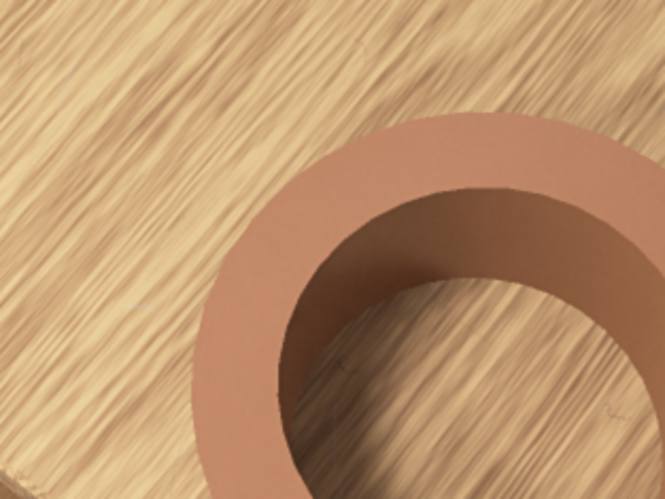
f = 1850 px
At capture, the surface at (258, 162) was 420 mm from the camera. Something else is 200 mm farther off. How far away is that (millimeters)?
Going by the figure you gave, it's 620 mm.
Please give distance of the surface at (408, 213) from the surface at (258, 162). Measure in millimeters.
It comes to 63 mm.
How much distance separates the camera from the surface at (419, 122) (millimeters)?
The depth is 367 mm.
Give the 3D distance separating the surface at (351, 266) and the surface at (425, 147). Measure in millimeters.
29 mm
